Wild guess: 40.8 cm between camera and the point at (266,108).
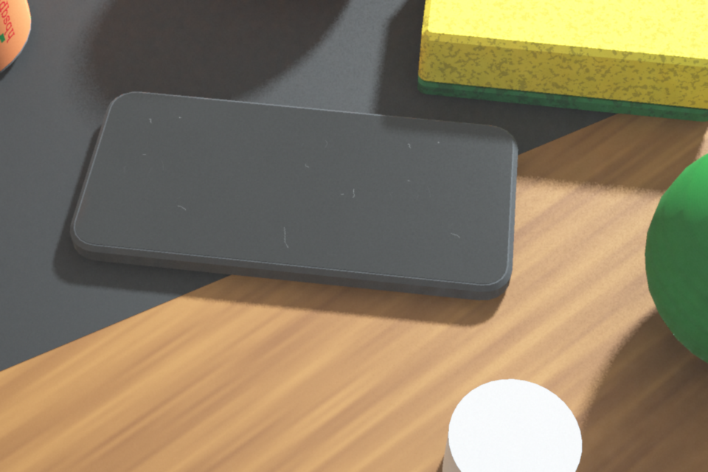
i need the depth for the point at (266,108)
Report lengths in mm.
418 mm

